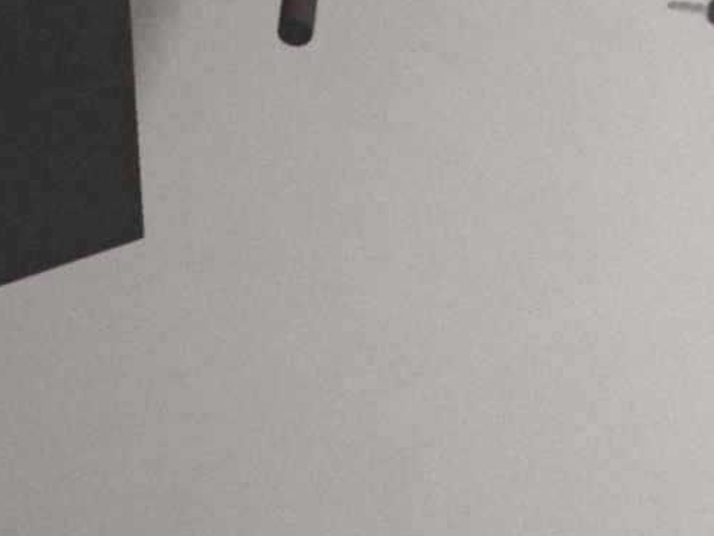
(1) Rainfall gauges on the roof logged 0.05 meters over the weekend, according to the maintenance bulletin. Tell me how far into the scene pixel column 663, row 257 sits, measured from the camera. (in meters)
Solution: Roughly 2.8 meters.
